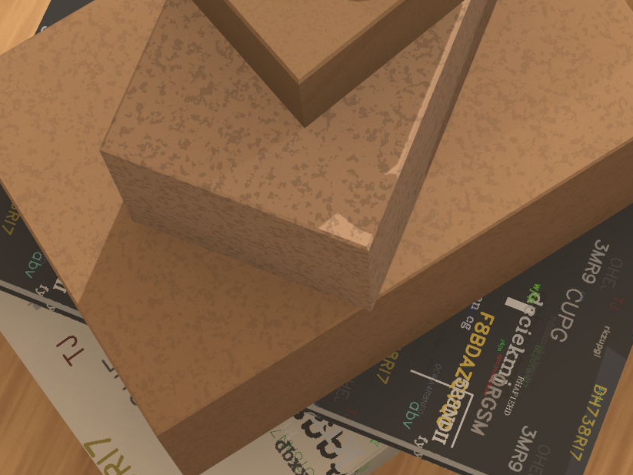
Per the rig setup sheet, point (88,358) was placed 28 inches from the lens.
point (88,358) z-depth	28 inches
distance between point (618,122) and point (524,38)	1.5 inches
